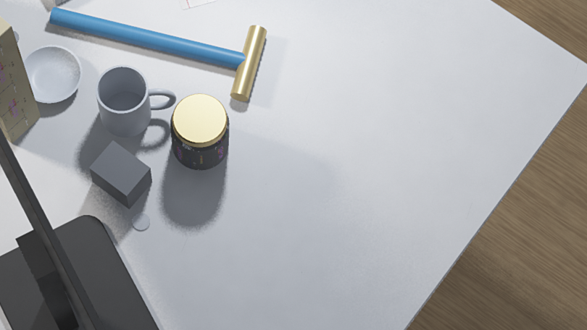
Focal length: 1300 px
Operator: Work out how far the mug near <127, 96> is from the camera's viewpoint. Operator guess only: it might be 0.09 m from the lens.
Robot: roughly 1.83 m
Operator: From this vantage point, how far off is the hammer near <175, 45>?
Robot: roughly 1.84 m
